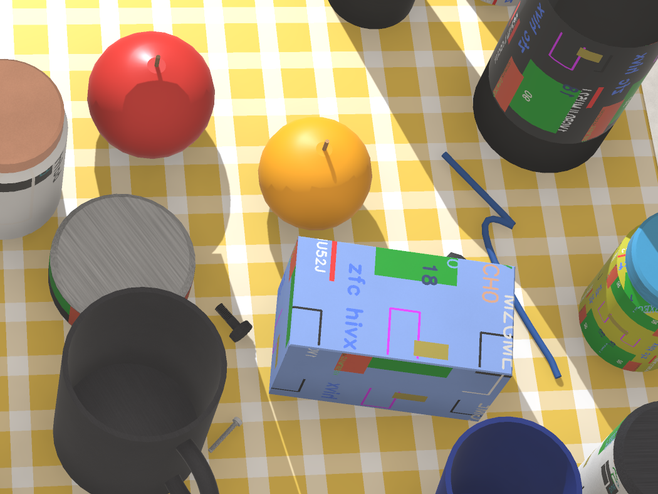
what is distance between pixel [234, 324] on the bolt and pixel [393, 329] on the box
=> 109mm or so.
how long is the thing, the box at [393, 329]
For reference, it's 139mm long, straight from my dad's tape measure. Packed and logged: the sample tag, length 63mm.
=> That's given as 139mm.
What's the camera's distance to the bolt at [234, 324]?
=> The depth is 1103mm.
